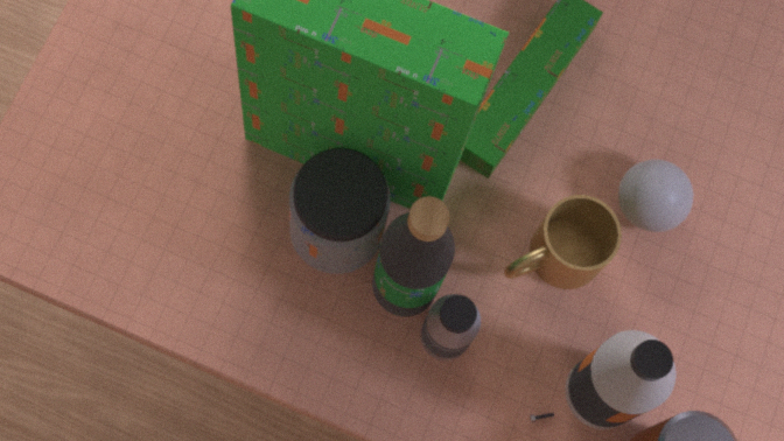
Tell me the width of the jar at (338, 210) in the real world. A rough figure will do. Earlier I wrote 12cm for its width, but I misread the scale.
8cm

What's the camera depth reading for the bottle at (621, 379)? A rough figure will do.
100cm

